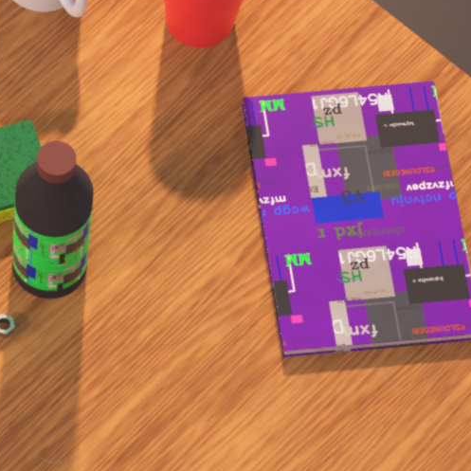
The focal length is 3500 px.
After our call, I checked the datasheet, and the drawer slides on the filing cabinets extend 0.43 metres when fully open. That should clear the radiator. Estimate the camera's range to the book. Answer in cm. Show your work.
Actual size ≈ 16.2 cm
Opposite edges: (262, 234), (457, 203)
Apparent size = √((457 − 262)² + (234 − 203)²) = 197 px
Depth = focal length × actual size / apparent size = 3500 × 16.2 / 197 = 287.8 cm
